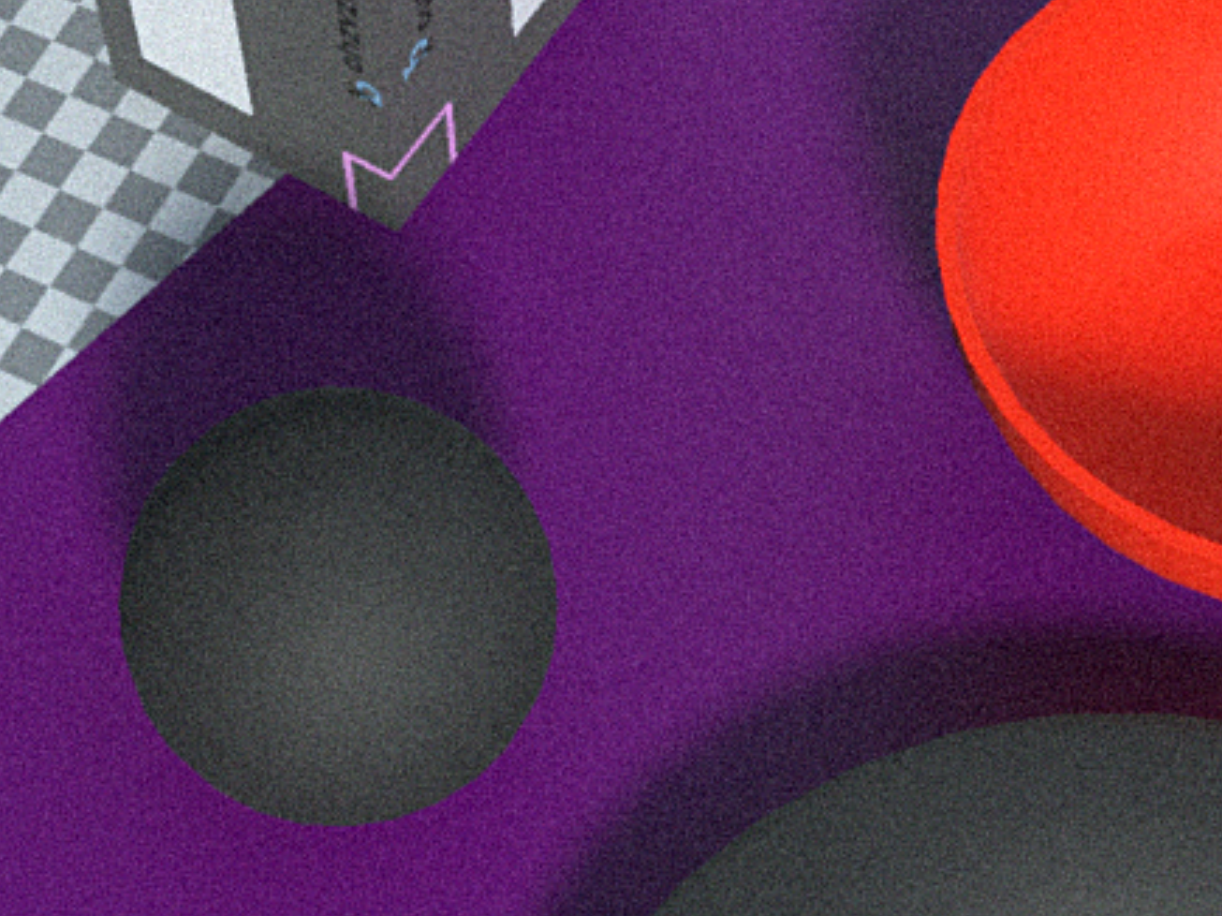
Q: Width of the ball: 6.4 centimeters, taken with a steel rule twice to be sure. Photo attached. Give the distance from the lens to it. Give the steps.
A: Real span ≈ 6.4 cm (given)
Edge pixels: (119, 606), (554, 606)
Span in the image = 554 - 119 = 435 px
Focal length ≈ 3250 px
Depth = focal length · real span / span in the image = 3250 · 6.4 / 435 = 47.8 cm
